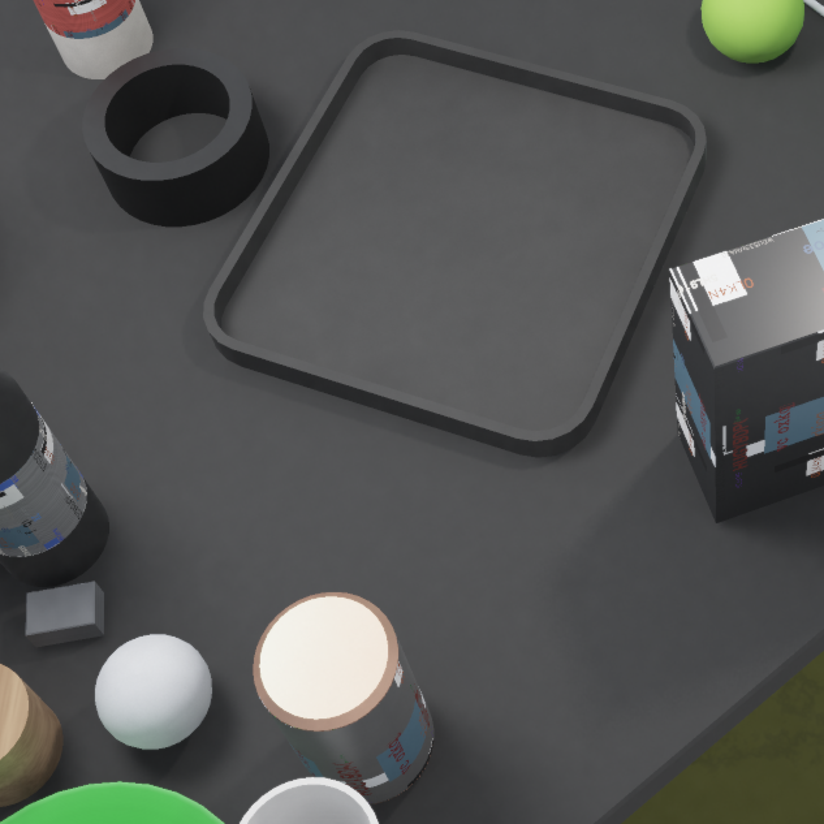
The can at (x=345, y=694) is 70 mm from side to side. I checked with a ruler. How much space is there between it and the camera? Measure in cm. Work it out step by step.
True size ≈ 7.0 cm (from the question)
Edge pixels: (285, 735), (407, 662)
Size in pixels = √((407 − 285)² + (735 − 662)²) = 142 px
Focal length ≈ 1720 px
Depth = focal length × true size / size in pixels = 1720 × 7.0 / 142 = 84.8 cm
